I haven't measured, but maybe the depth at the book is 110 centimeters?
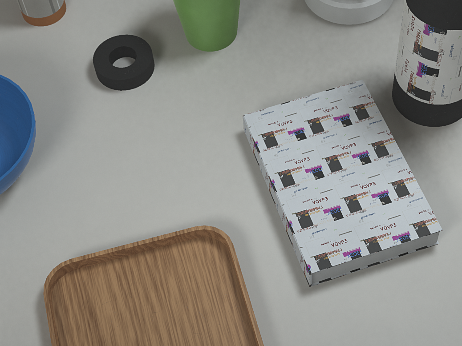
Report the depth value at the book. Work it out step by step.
Real size: about 14.3 cm
Opposite edges: (276, 206), (402, 153)
Apparent size = sqrt((402 - 276)^2 + (206 - 153)^2) = 137 px
Focal length: about 910 px
Distance from the camera = focal length * real size / apparent size = 910 * 14.3 / 137 = 95.0 cm
